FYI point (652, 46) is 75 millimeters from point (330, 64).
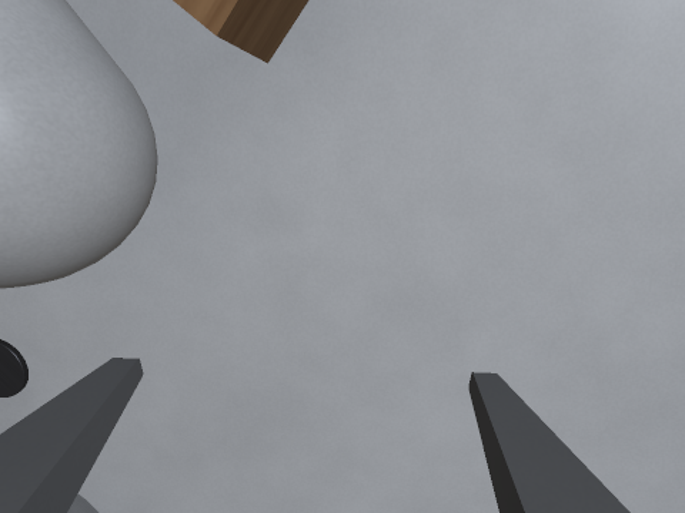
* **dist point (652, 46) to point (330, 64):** 75 millimeters
